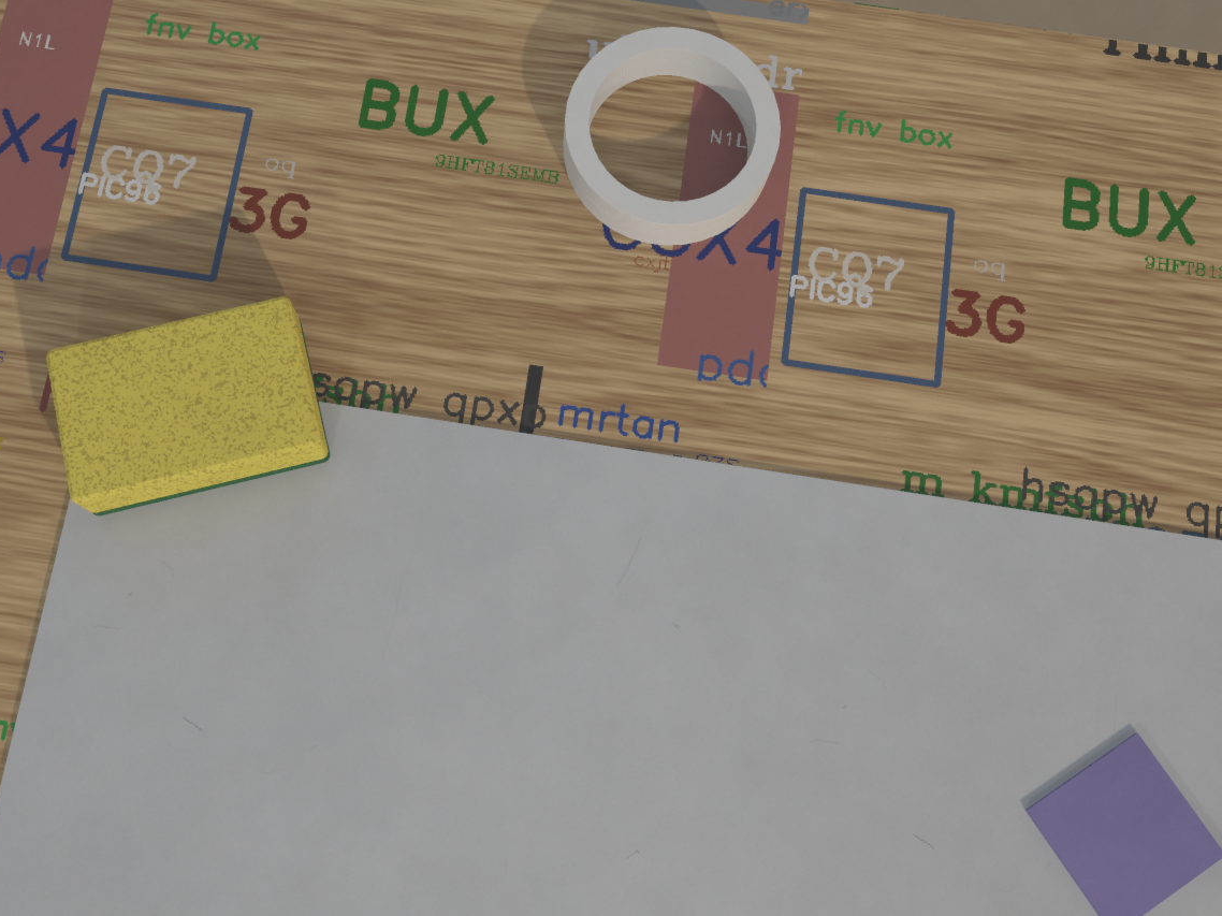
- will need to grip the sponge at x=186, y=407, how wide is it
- 7.3 cm.
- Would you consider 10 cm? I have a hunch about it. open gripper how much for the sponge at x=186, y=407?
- 7.3 cm.
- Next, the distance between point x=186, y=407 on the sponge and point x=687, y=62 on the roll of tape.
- 27.9 cm.
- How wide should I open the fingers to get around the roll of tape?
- 9.7 cm.
